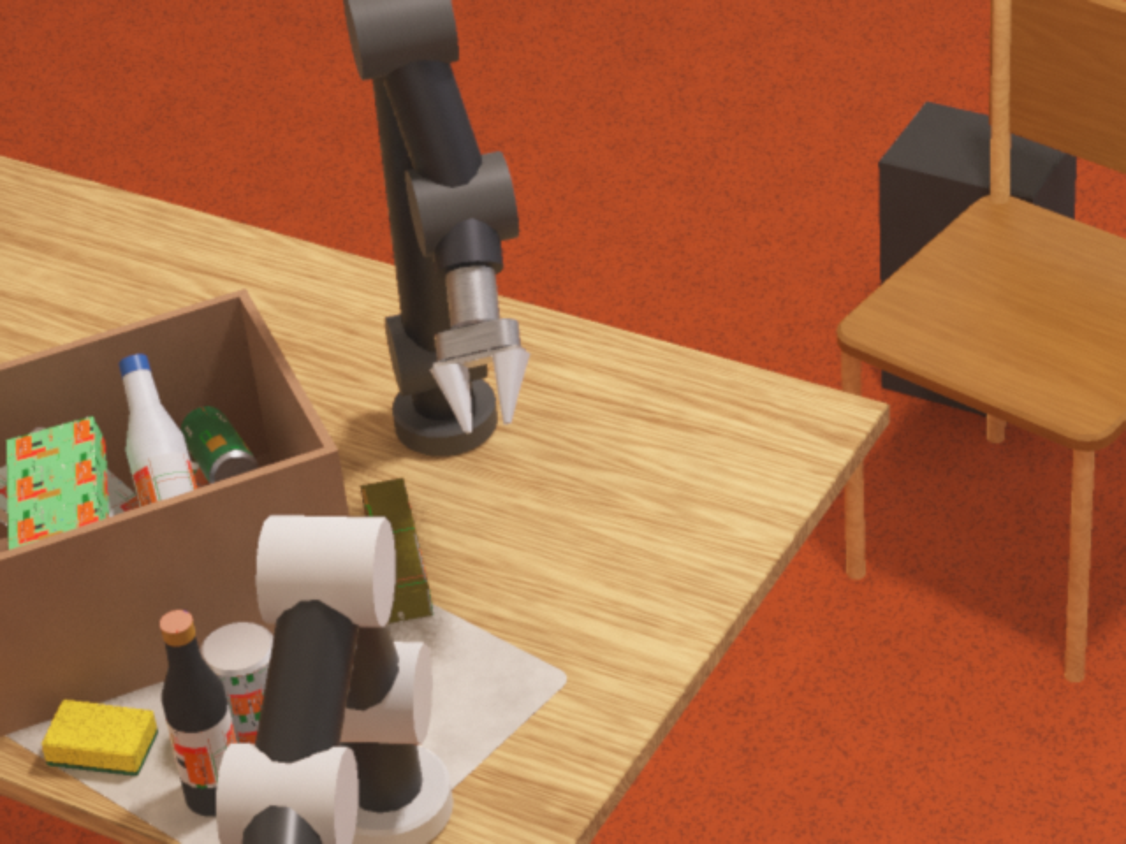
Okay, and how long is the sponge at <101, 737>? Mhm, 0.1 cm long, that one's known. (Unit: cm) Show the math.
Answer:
0.1 cm can't be right, so I'll go by the picture.
Distance ≈ 287.3 cm
Edges: (48, 732), (152, 744)
Span in pixels = sqrt((152 - 48)^2 + (744 - 732)^2) = 105 px
Focal length ≈ 2920 px
Real span = distance * span in pixels / focal length = 287.3 * 105 / 2920 = 10.3 cm
